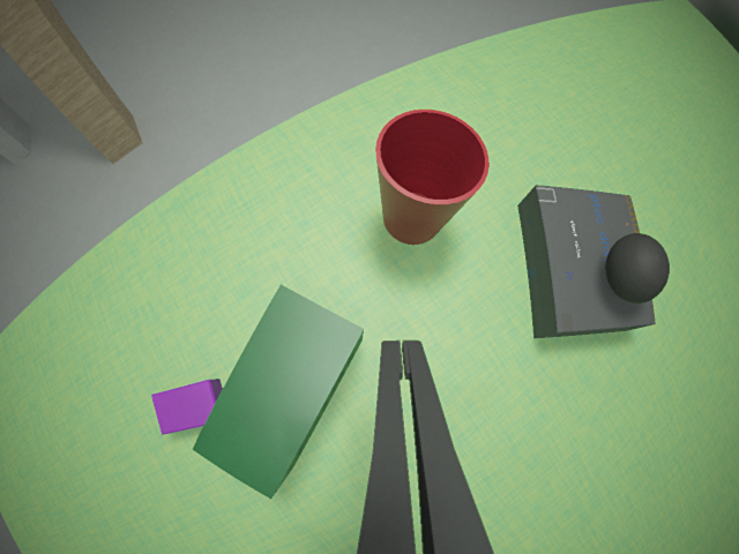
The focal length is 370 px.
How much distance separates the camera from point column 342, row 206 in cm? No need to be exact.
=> ~32 cm
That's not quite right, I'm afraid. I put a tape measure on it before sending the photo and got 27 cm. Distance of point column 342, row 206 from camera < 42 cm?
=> Yes
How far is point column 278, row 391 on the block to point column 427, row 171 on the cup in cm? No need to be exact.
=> ~17 cm
